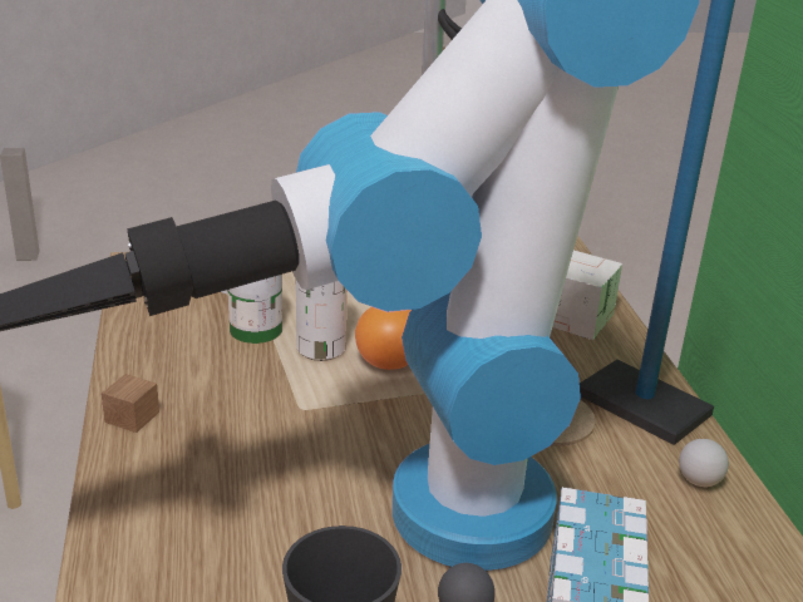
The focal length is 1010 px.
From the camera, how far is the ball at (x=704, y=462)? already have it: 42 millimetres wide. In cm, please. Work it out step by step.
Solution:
Actual span ≈ 4.2 cm, as given
Edges: (679, 462), (728, 462)
Apparent span = 728 − 679 = 49 px
Distance = focal length × actual span ÷ apparent span = 1010 × 4.2 ÷ 49 = 86.6 cm
